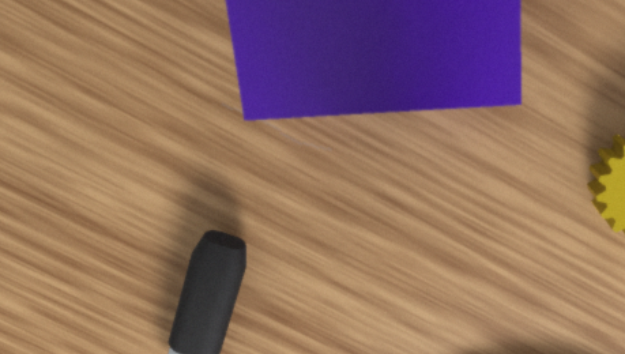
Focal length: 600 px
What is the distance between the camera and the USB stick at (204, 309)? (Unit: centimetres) 16.1
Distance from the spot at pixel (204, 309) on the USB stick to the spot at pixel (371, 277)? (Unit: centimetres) 4.4
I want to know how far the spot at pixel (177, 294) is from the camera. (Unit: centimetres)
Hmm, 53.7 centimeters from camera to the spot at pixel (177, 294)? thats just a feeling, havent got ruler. 17.2
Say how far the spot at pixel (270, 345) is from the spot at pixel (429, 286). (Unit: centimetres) 4.9
